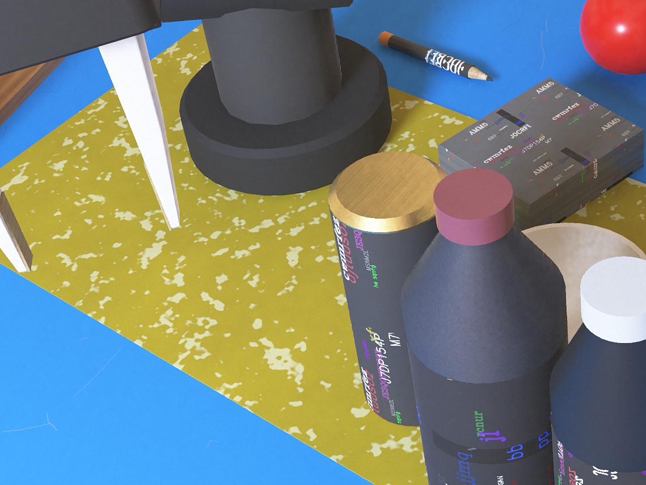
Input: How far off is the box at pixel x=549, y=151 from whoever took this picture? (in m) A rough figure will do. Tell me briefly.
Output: The depth is 0.76 meters.
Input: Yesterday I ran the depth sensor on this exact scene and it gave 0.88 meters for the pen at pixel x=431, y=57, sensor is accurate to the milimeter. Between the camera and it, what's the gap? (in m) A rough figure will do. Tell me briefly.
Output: 0.88 meters from the camera.
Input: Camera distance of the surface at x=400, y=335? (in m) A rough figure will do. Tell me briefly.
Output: 0.62 meters.
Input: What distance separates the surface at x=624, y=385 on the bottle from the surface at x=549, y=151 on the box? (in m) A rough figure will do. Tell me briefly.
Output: Straight line: 0.29 meters.
